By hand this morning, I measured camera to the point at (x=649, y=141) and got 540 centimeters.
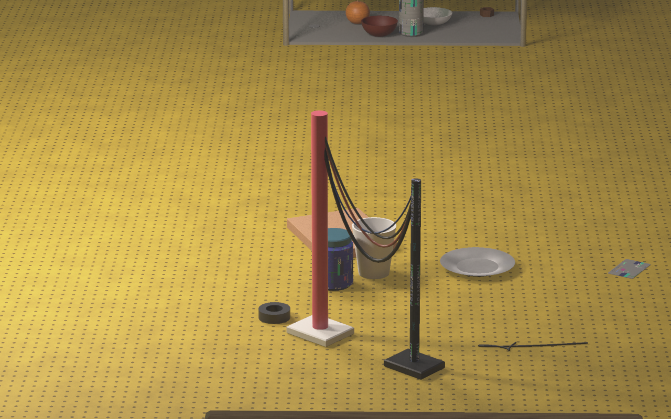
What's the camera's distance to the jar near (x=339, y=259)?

461 centimeters.

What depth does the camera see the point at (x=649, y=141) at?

540 centimeters.

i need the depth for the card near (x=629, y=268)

473 centimeters.

